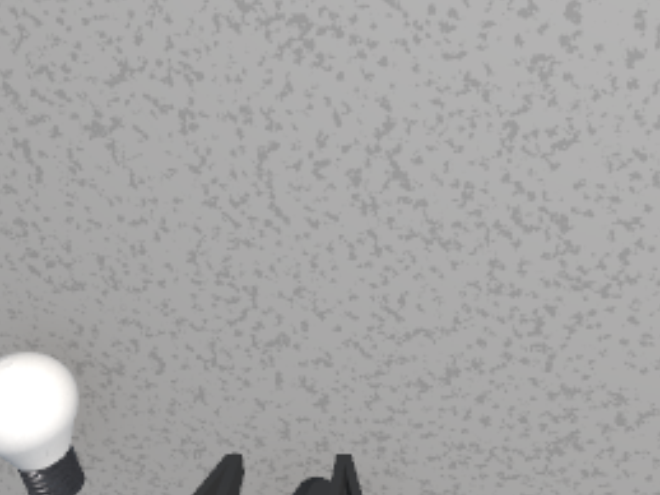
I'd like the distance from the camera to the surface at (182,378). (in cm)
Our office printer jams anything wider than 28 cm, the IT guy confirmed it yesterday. 17.7 cm.
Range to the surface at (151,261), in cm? 16.1 cm.
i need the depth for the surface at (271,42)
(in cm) 13 cm.
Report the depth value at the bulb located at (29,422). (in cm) 16.7 cm.
